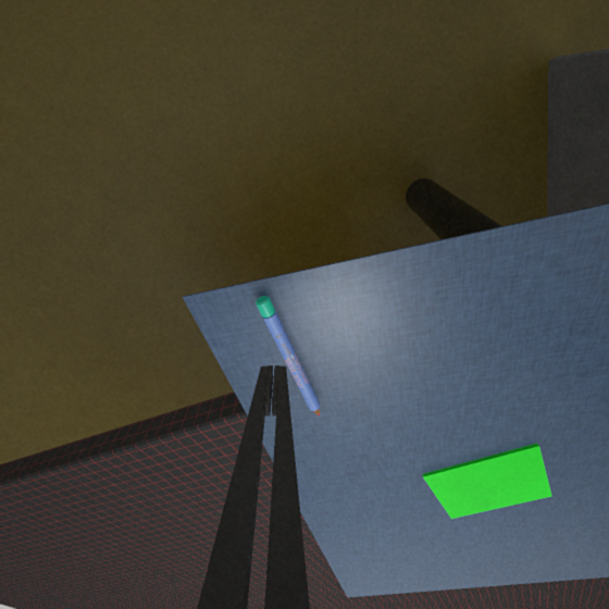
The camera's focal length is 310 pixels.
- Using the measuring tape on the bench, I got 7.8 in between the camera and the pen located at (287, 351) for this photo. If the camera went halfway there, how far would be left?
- 3.9 in
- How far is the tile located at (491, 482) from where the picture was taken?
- 11.9 in
